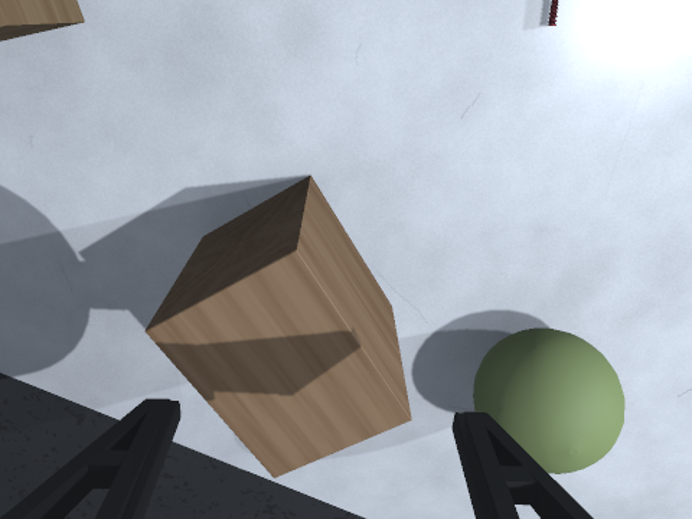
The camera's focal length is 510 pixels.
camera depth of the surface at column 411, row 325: 9 inches
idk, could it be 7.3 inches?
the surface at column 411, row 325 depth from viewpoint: 9 inches
